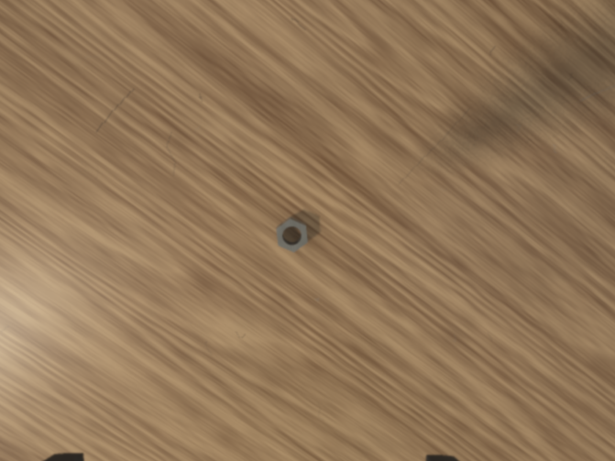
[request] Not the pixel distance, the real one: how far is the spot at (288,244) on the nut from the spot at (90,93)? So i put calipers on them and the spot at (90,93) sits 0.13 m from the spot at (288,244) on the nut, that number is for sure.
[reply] 0.13 m
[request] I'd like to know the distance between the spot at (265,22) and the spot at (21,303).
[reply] approx. 0.206 m
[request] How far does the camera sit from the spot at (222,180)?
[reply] approx. 0.24 m
